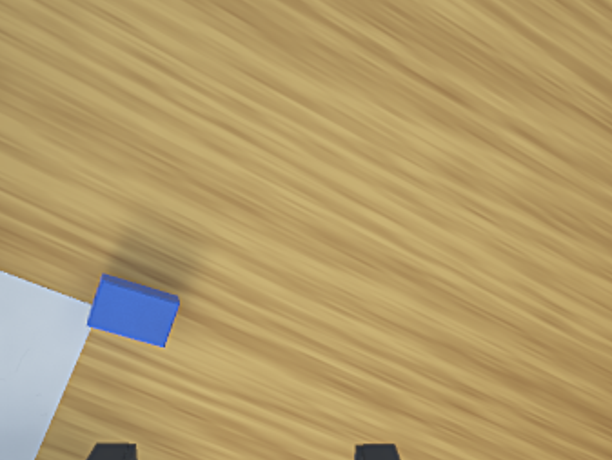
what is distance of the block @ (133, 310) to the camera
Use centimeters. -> 37 centimeters
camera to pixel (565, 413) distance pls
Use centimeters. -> 46 centimeters
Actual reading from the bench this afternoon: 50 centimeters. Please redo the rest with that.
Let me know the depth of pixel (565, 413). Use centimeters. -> 50 centimeters
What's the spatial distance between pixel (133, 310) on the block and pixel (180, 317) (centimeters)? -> 3 centimeters
